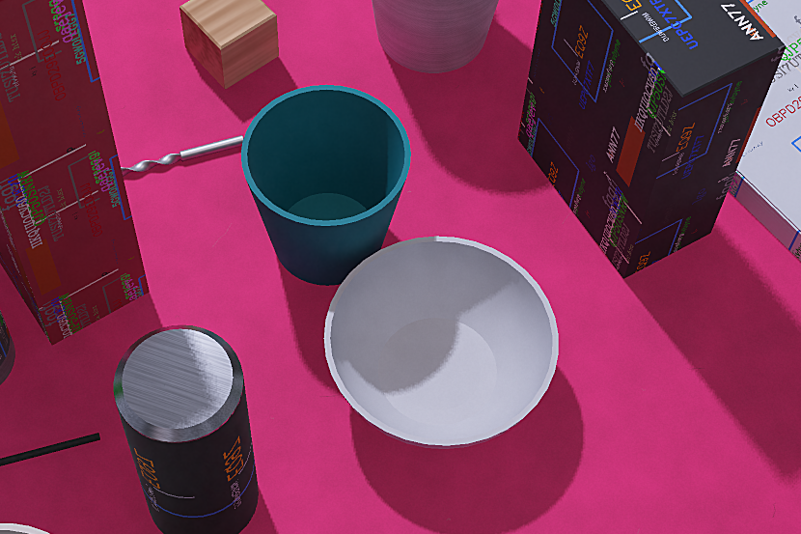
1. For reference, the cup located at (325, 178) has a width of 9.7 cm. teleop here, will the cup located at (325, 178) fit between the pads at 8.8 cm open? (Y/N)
N.
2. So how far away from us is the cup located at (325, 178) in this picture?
96.8 cm.
